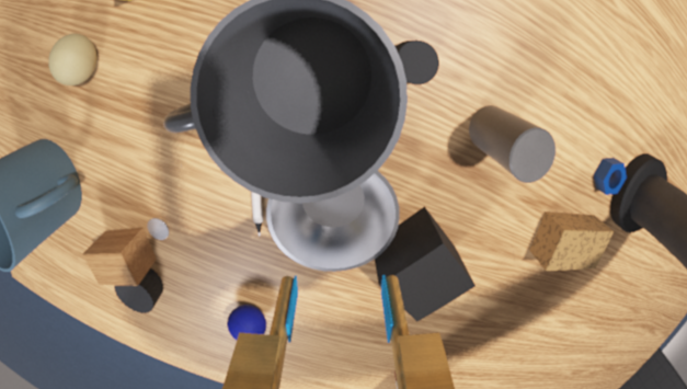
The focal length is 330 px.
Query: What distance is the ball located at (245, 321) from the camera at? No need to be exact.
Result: 29 cm
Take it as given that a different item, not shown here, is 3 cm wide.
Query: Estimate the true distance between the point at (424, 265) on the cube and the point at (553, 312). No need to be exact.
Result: 26 cm
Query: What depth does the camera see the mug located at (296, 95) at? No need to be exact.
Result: 23 cm
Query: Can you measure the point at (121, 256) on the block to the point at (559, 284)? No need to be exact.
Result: 46 cm
